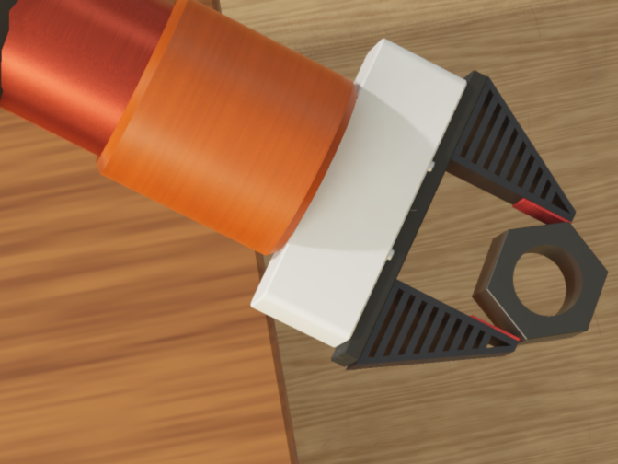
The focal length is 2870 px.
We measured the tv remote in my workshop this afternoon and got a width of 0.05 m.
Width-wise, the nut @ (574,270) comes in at 0.04 m.
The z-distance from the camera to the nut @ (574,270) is 1 m.
